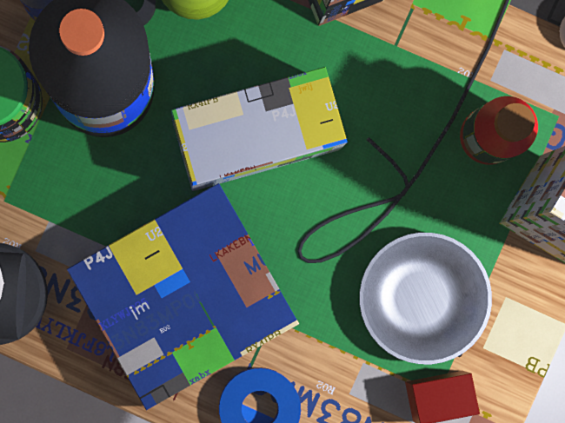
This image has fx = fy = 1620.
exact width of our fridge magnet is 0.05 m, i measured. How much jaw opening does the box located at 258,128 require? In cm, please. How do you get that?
Distance ≈ 134.6 cm
Opposite edges: (247, 89), (270, 168)
Apparent size = √((270 − 247)² + (168 − 89)²) = 82 px
Real size = distance × apparent size / focal length = 134.6 × 82 / 1620 = 6.8 cm
